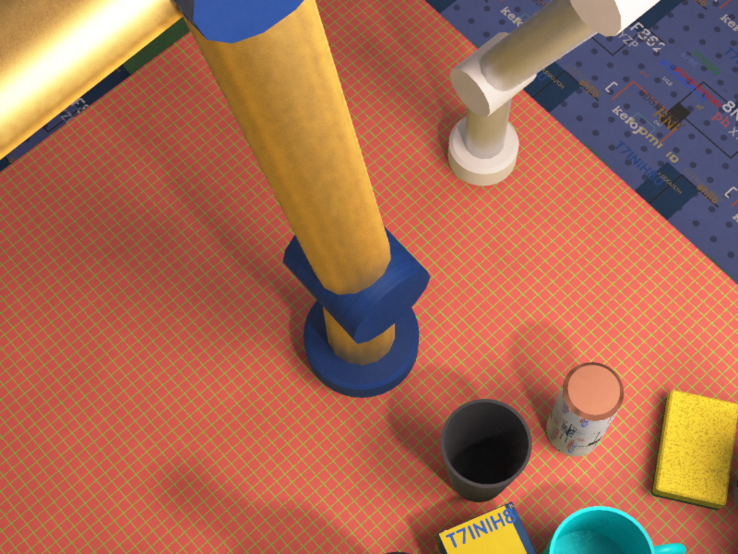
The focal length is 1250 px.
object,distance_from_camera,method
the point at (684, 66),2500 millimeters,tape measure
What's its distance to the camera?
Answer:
2500 millimeters
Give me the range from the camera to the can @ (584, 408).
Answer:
1145 millimeters
